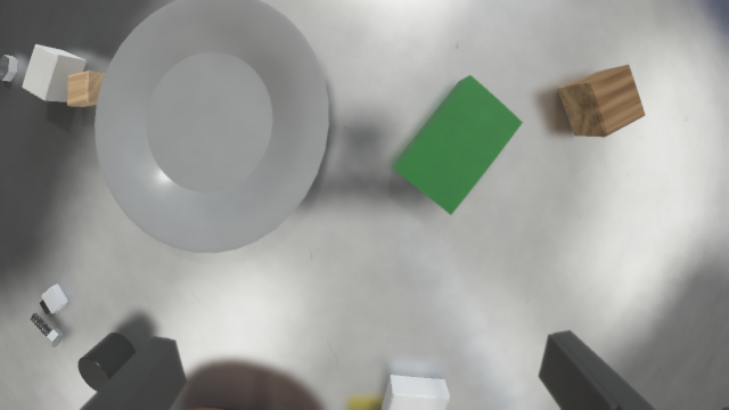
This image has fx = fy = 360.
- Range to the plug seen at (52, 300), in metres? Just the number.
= 0.211
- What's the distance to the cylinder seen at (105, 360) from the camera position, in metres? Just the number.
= 0.194
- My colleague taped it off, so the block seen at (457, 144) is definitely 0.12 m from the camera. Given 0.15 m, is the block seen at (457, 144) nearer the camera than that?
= Yep.
